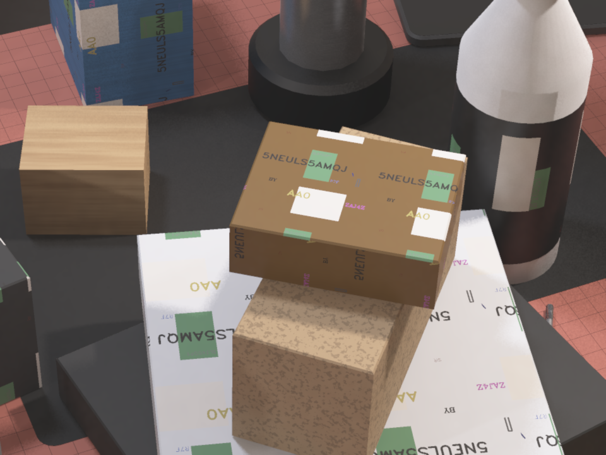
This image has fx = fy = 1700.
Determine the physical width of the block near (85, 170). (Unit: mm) 69 millimeters
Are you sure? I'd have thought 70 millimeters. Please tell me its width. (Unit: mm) 69 millimeters
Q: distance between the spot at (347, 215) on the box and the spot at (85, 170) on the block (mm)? 219 millimeters
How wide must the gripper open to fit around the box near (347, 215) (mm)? 90 millimeters
